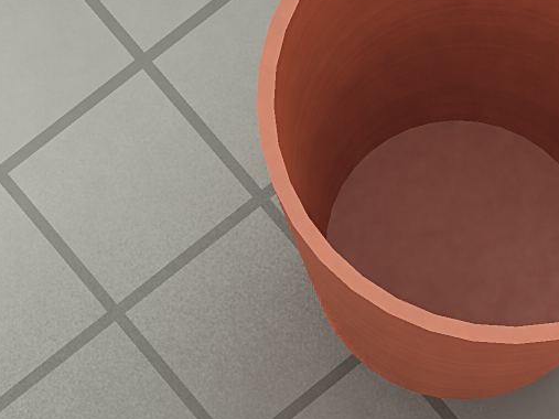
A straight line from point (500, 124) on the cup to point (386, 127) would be 2.4 cm long.
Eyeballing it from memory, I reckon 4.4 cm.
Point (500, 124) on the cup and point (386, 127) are 2.4 cm apart.
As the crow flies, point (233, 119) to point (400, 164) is 3.6 cm.
